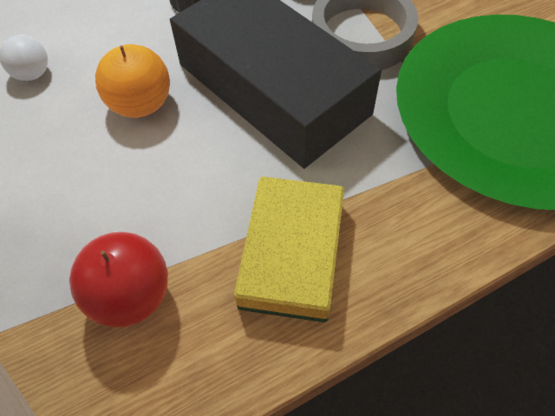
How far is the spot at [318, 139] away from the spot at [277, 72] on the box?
0.061 metres
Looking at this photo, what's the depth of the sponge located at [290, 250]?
0.379 metres
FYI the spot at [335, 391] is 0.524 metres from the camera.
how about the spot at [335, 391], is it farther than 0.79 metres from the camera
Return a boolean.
false
